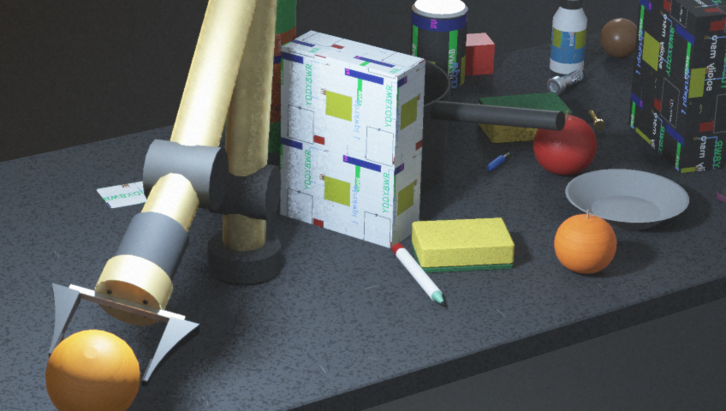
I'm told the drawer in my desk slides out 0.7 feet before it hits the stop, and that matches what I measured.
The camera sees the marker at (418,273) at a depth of 7 feet.
